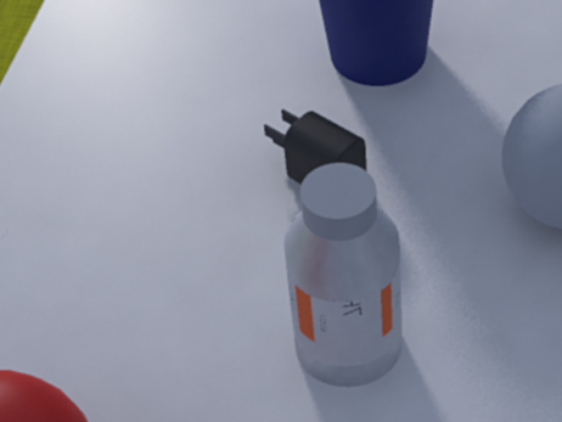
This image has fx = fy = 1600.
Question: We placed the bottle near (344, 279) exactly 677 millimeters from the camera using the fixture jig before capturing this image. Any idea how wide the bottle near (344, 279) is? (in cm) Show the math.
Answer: Depth = 67.7 cm (as stated)
Endpoints: (287, 276), (400, 272)
Span in the image = sqrt((400 - 287)**2 + (276 - 272)**2) = 113 px
Real span = depth * span in the image / focal length = 67.7 * 113 / 1600 = 4.8 cm
